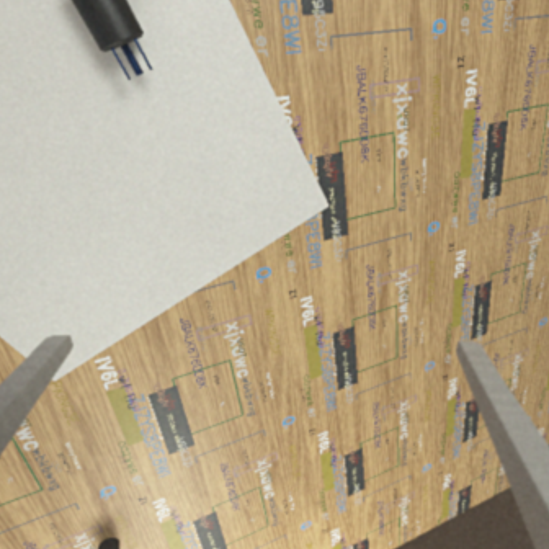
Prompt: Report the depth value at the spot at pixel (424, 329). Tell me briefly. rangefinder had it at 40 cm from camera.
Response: The z-distance from the camera to the spot at pixel (424, 329) is 40 cm.

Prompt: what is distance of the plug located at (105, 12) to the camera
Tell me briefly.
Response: Relative to the camera, the plug located at (105, 12) sits at a depth of 20 cm.

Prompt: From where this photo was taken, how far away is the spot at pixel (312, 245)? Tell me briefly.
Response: The camera sees the spot at pixel (312, 245) at a depth of 32 cm.

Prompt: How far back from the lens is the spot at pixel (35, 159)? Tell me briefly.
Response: The camera sees the spot at pixel (35, 159) at a depth of 25 cm.

